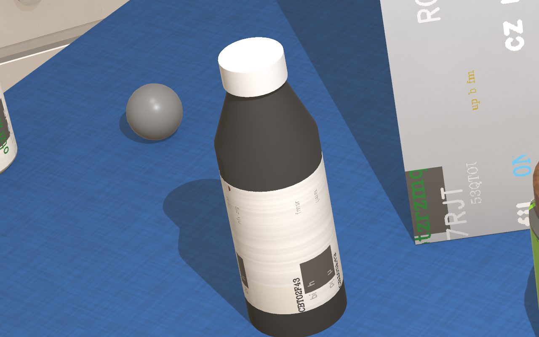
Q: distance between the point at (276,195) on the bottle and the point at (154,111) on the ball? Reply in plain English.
Looks like 8.1 inches.
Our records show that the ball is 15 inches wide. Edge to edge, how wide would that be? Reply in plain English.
About 1.2 inches, going by the photo. Is 15 inches a typo?
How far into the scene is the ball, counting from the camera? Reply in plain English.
Around 47 inches.
